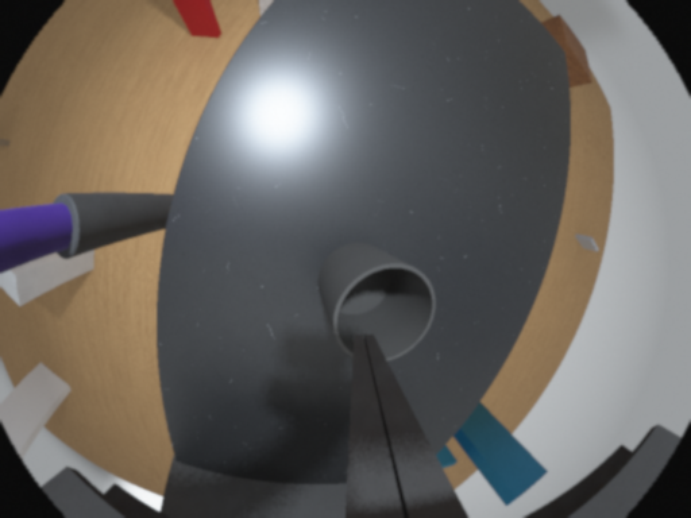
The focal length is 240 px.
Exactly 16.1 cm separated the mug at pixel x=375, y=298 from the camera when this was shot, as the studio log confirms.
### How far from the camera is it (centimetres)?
16.1 cm.

